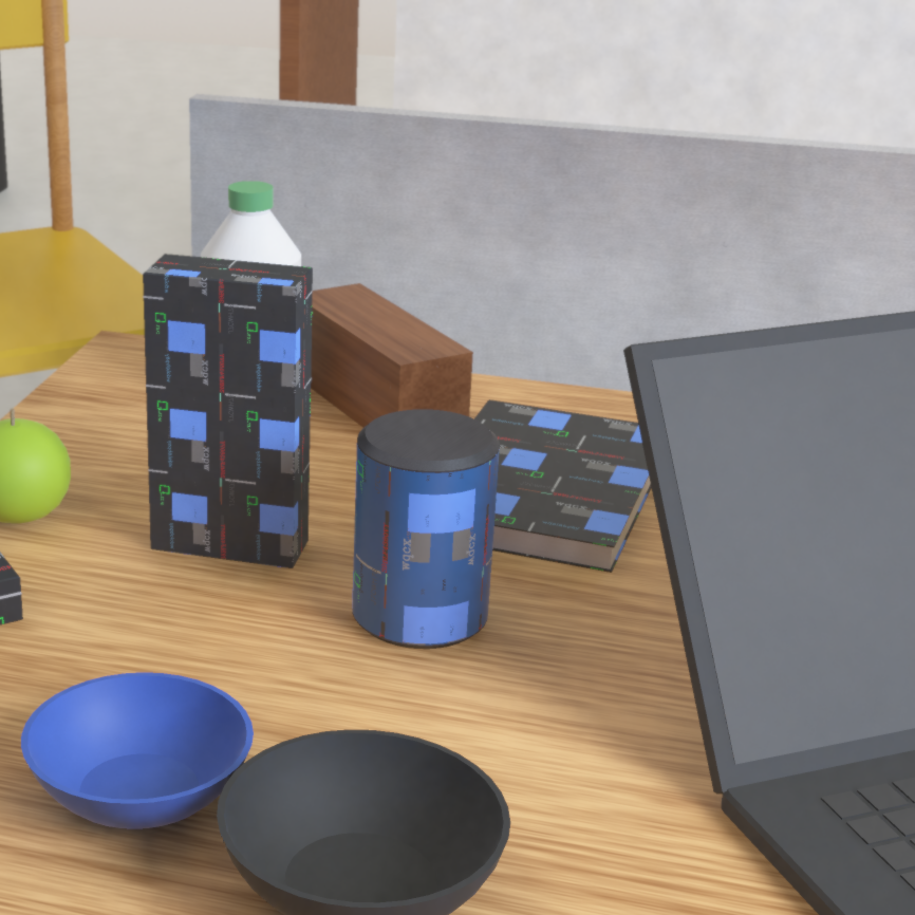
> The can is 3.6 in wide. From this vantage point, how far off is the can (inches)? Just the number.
43.8
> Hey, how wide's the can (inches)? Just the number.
3.6
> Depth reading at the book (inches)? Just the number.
52.8
